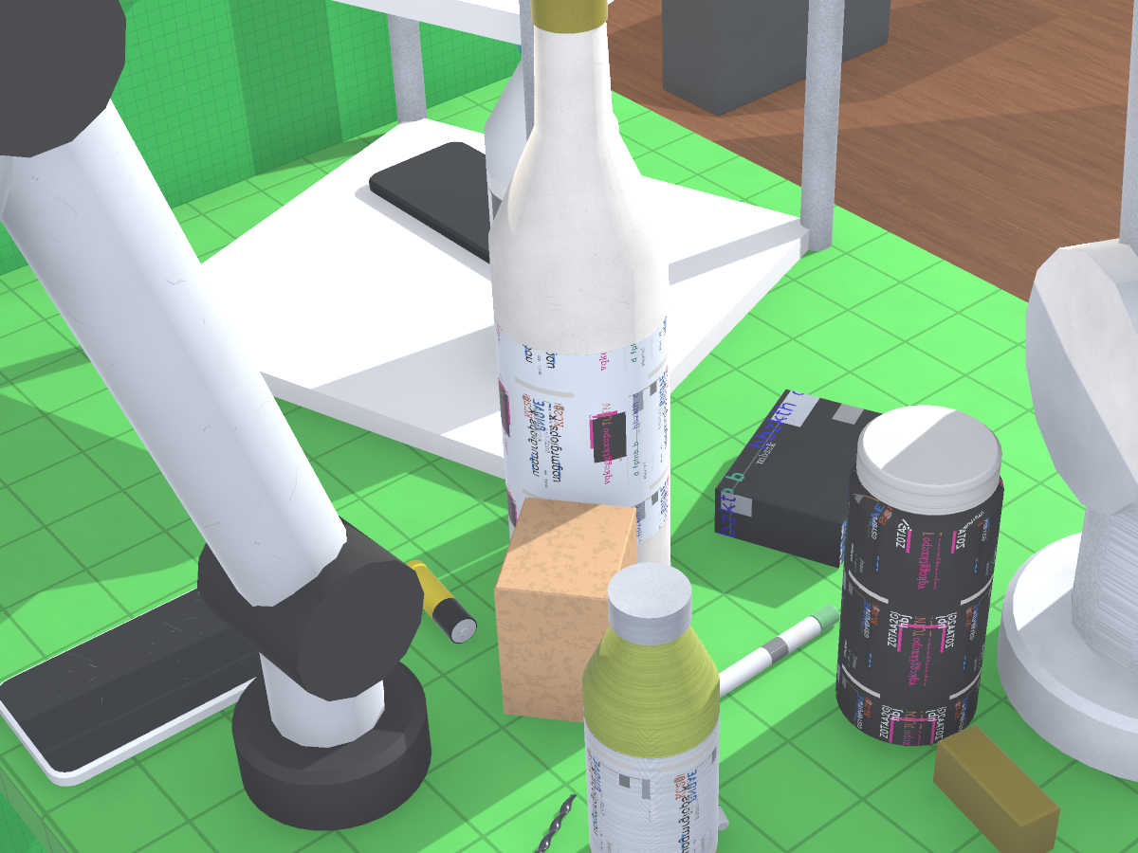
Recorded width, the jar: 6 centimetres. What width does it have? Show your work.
Real size = 6.0 cm (from the question)
There's nothing to calculate: the width is 6.0 cm.
